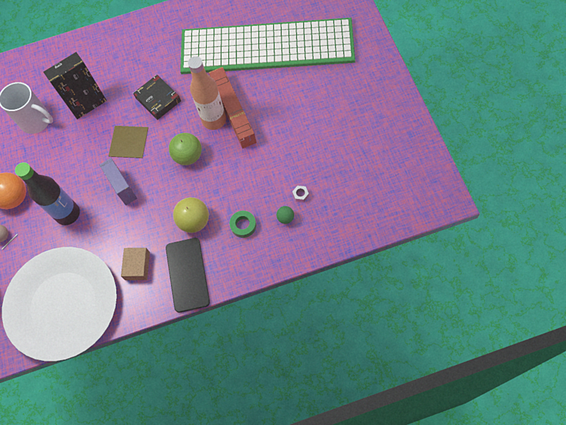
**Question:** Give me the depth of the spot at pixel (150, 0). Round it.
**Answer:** The distance from the camera to the spot at pixel (150, 0) is 2.9 m.

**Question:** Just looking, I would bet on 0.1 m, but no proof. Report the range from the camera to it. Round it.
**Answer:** The spot at pixel (150, 0) has a depth from the camera of 2.9 m.

